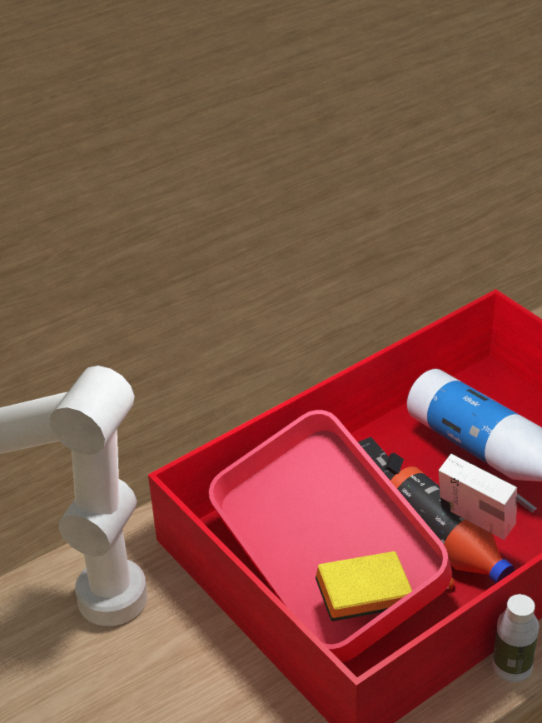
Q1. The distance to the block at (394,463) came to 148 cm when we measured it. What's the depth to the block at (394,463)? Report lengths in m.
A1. No need to estimate: it's 1.48 meters.

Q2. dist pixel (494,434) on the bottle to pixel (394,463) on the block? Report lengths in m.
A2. It comes to 0.12 meters.

